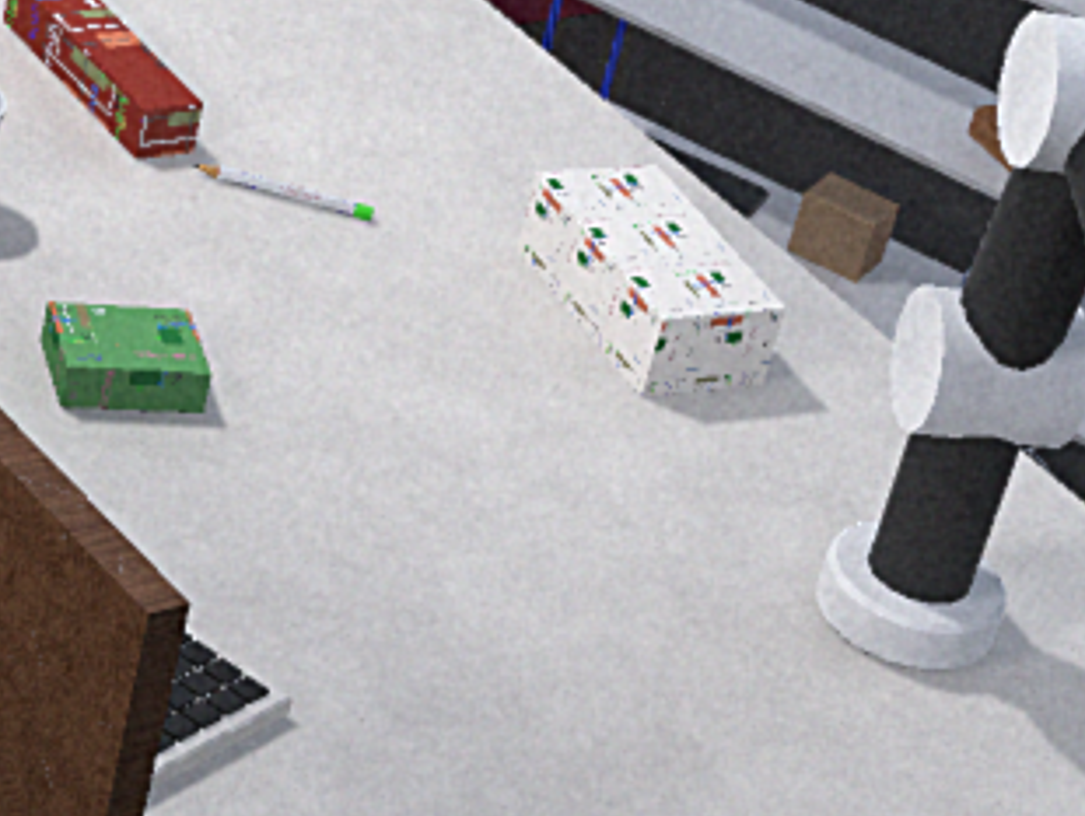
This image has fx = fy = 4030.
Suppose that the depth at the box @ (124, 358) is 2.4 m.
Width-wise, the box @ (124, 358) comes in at 0.09 m.
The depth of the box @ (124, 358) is 2.4 m.
